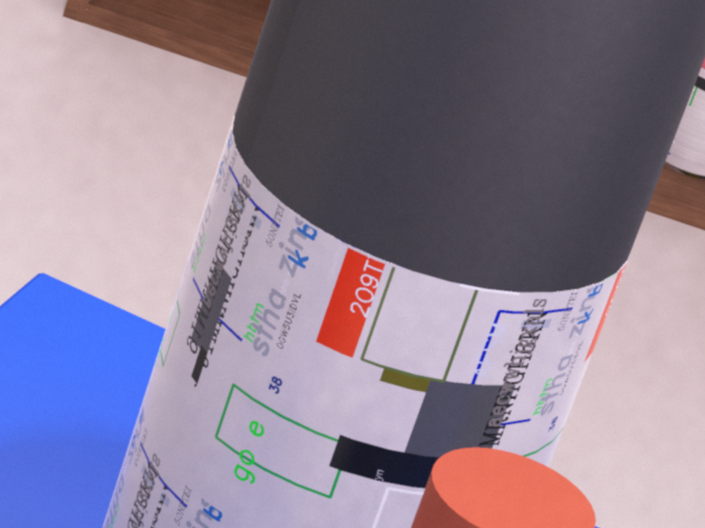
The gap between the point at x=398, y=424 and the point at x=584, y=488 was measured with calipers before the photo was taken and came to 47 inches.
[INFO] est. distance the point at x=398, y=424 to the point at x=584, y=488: 47 inches
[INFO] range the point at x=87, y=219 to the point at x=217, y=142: 6 inches
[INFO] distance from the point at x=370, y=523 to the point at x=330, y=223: 2 inches
